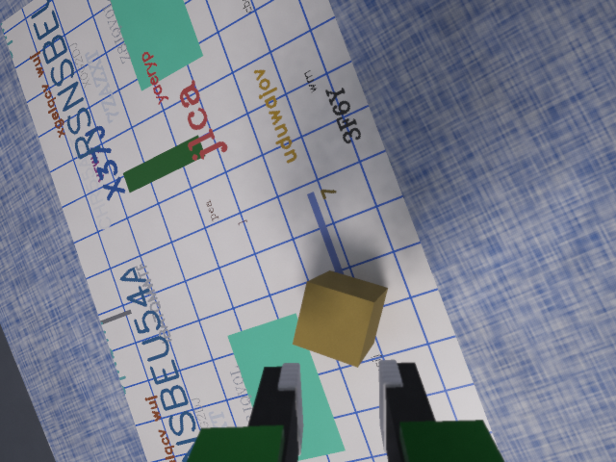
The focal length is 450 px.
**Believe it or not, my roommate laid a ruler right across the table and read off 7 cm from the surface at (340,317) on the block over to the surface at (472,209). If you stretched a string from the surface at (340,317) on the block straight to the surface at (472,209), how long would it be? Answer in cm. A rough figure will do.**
Straight line: 7 cm.

